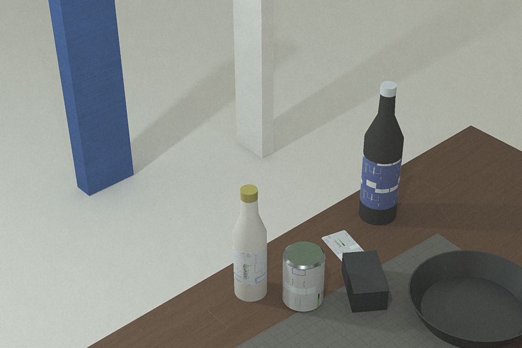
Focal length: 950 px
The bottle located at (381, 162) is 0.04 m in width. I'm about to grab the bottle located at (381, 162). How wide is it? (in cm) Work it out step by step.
Real size ≈ 4.0 cm (your figure)
Answer: 4.0 cm
